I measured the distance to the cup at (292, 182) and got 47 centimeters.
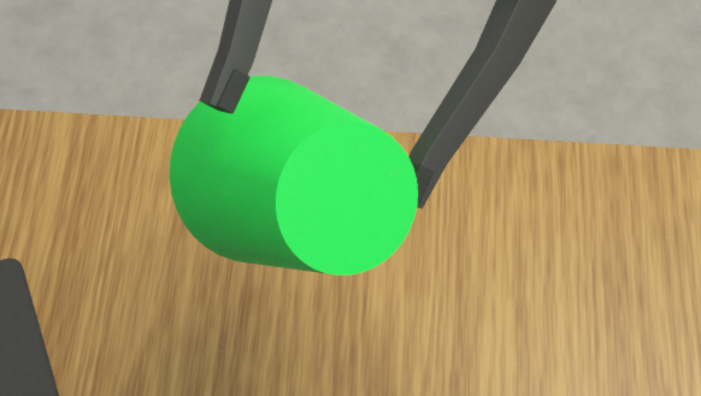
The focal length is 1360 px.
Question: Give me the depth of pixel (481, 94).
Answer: 53.8 centimeters.

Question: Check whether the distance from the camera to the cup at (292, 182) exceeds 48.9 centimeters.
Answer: No.

